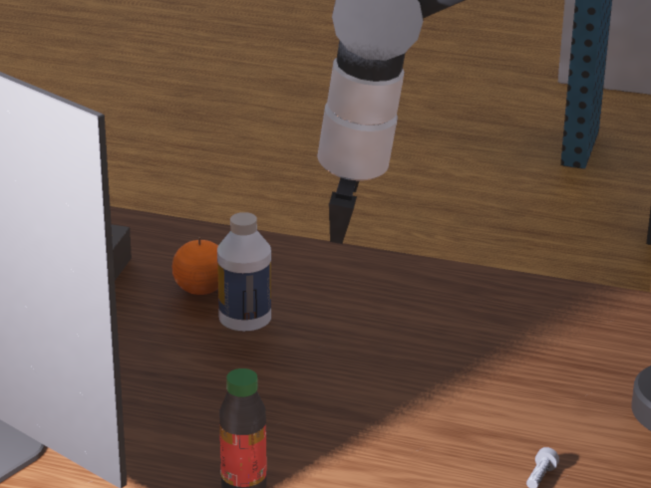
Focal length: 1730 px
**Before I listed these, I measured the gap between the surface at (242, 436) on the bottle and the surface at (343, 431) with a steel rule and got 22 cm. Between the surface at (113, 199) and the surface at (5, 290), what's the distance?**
Around 285 cm

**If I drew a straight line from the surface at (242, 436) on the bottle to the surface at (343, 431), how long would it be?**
22 cm

